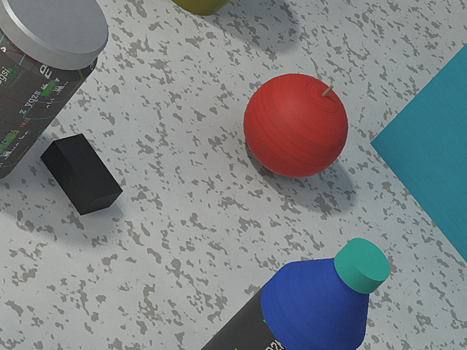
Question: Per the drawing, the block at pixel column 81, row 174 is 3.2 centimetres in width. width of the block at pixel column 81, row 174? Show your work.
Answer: Actual size ≈ 3.2 cm (given)
Answer: 3.2 cm
